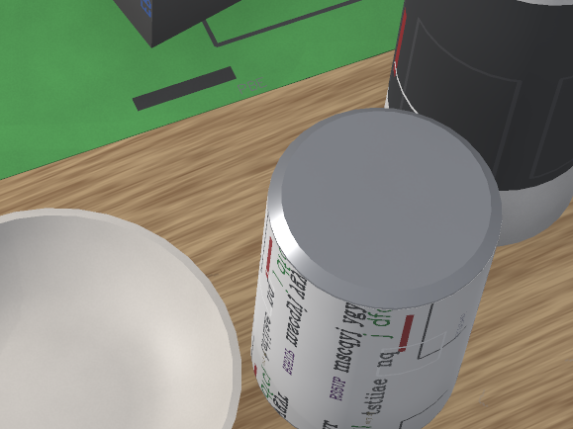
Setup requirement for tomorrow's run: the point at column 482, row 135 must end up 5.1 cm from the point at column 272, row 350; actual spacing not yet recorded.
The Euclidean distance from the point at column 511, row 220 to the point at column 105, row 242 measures 14.7 cm.
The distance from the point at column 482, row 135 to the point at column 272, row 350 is 10.2 cm.
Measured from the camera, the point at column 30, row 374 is 76.9 cm away.
